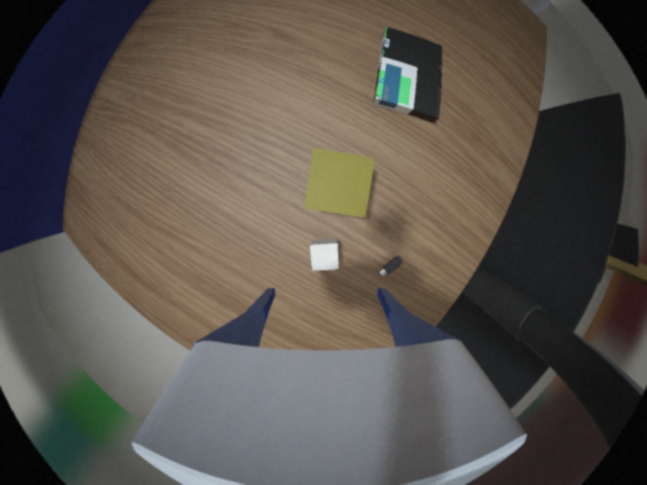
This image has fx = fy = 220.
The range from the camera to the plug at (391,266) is 28 centimeters.
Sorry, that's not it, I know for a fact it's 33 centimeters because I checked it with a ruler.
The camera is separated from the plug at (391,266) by 33 centimeters.
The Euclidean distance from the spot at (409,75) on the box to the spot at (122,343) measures 329 centimeters.
